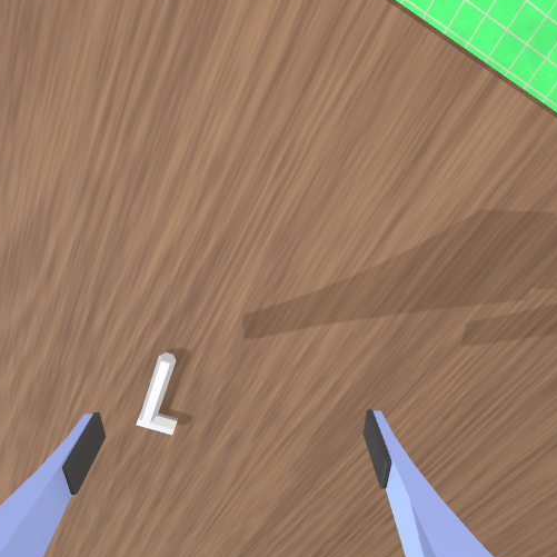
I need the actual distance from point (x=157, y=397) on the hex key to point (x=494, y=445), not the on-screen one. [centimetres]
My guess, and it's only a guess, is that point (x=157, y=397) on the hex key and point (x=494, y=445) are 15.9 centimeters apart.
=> 17 cm.
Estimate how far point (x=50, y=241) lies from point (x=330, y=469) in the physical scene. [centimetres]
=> 17.4 cm.
